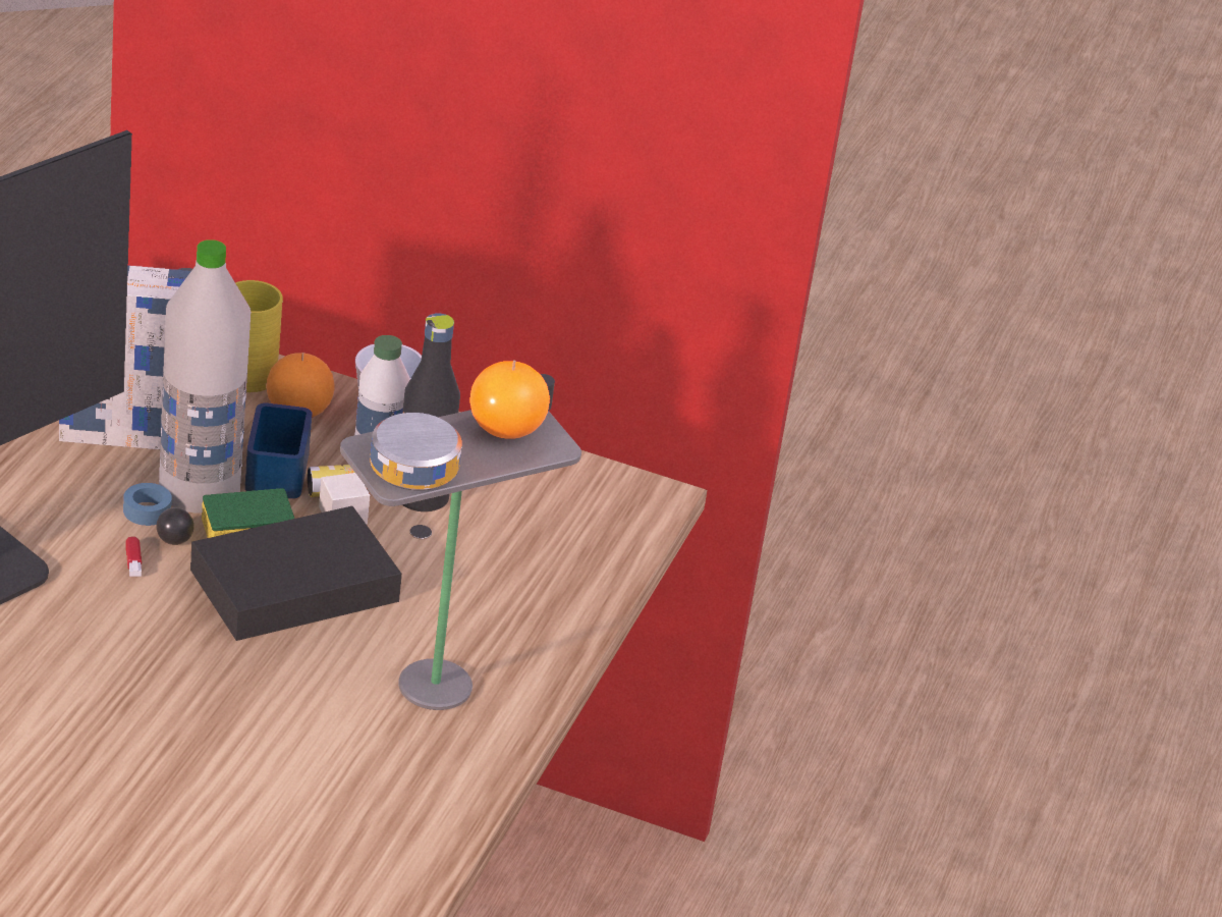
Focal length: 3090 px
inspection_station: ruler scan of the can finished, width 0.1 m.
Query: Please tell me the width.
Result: 0.1 m.
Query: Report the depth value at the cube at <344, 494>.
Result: 3.96 m.
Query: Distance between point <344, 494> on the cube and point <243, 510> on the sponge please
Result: 0.13 m.
